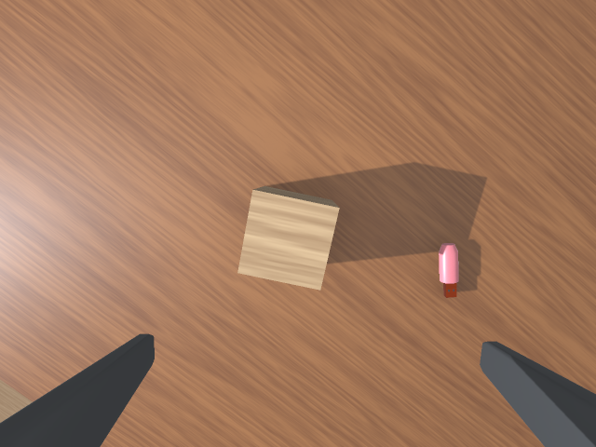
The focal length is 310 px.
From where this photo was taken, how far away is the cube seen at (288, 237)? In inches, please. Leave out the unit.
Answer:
7.3
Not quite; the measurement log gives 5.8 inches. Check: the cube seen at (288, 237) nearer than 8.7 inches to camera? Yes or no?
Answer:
yes
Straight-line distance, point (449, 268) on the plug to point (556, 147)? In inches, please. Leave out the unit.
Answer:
3.6
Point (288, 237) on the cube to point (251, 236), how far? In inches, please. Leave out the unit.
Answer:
0.7
